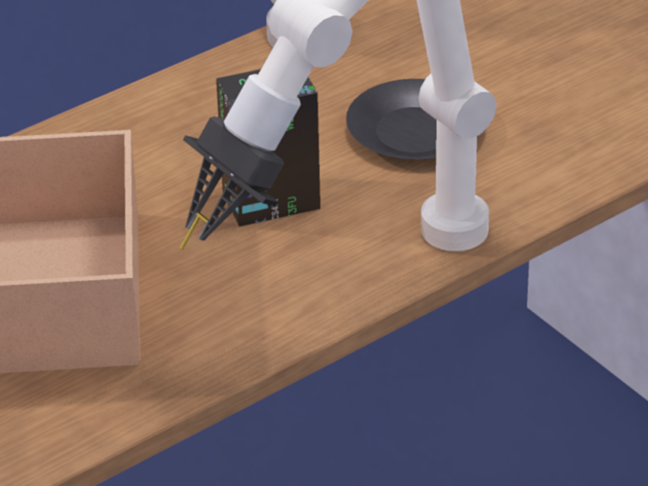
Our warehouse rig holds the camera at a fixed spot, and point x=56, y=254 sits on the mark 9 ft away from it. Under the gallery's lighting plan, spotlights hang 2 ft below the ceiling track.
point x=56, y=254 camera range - 9 ft
